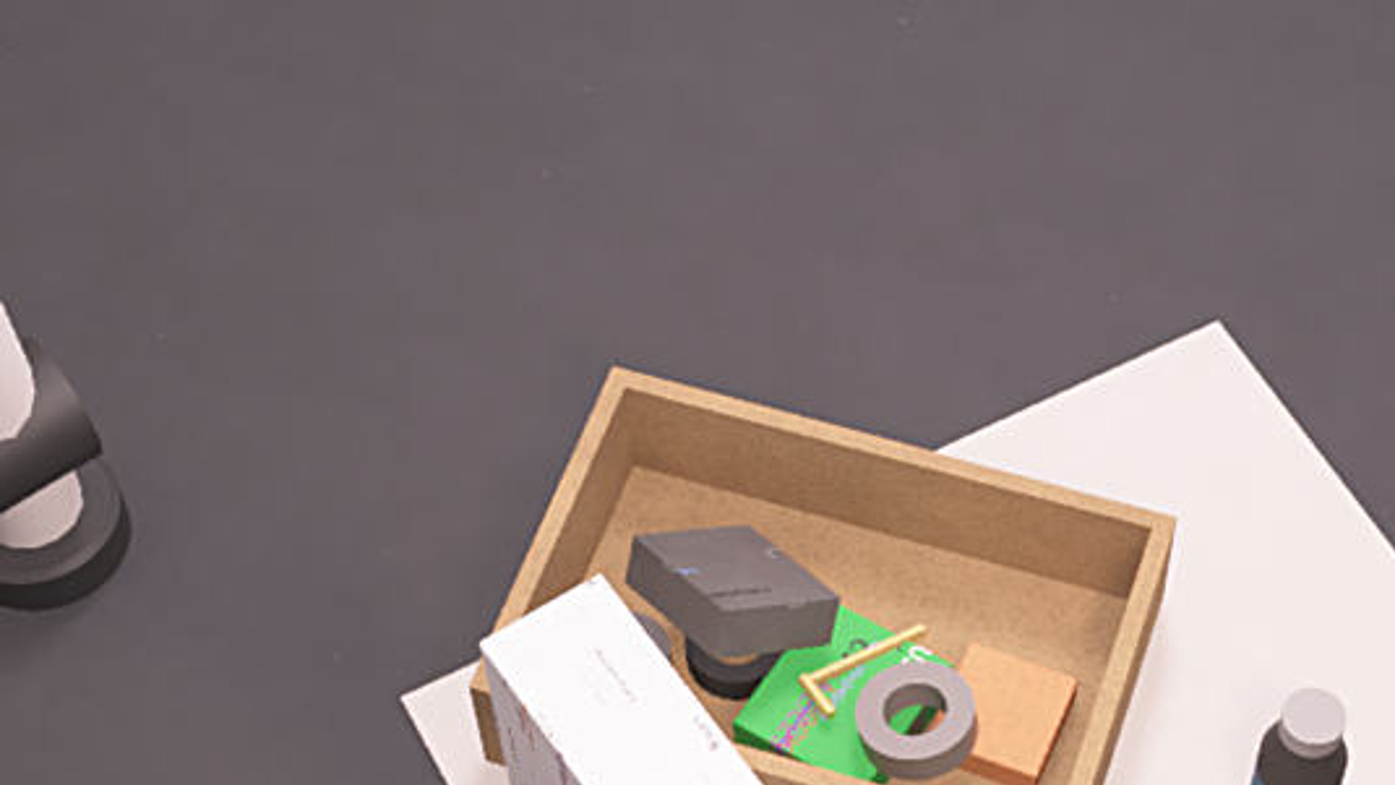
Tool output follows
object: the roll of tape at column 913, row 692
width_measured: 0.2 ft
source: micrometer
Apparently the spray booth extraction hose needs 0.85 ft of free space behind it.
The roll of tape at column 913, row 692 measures 0.2 ft across.
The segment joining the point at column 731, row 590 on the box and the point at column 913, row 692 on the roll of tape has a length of 0.4 ft.
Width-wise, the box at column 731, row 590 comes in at 0.3 ft.
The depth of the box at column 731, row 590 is 5.2 ft.
